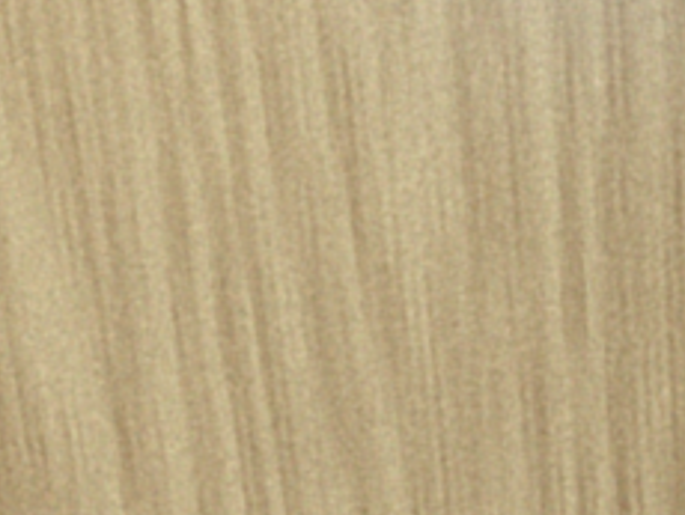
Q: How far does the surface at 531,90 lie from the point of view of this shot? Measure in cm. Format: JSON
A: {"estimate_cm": 38}
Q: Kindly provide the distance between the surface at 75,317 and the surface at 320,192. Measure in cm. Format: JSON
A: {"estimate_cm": 8}
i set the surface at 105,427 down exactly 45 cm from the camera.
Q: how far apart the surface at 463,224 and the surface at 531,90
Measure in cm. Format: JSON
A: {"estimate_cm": 4.6}
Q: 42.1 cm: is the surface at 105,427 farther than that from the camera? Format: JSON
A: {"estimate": true}
